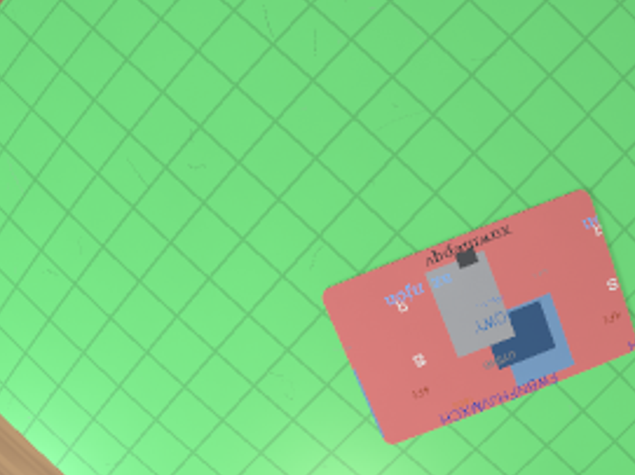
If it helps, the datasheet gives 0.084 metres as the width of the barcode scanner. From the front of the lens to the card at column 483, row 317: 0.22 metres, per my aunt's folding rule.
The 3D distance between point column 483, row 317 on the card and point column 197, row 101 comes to 0.117 metres.
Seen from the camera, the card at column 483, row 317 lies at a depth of 0.22 metres.
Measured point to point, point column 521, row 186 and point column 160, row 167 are 0.118 metres apart.
